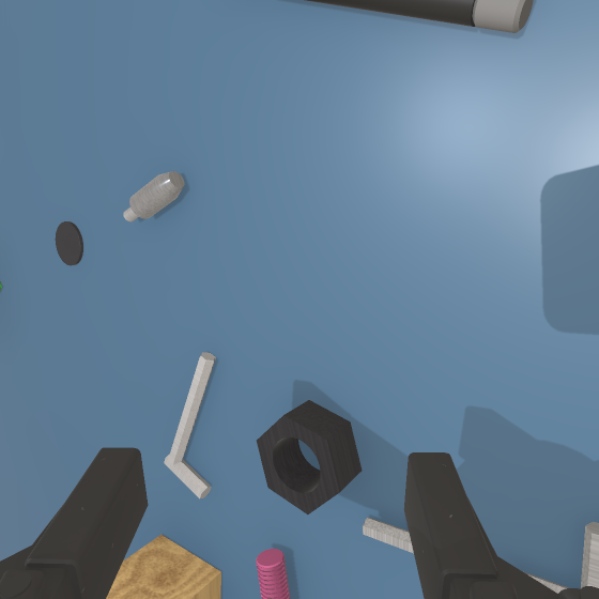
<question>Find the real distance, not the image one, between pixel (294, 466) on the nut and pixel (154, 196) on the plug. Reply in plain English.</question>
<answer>Roughly 4.8 inches in a straight line.</answer>
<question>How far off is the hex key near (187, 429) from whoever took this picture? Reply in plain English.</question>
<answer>That's 8.8 inches.</answer>
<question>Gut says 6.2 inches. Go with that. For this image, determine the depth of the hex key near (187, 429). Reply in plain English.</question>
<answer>Approximately 8.8 inches.</answer>
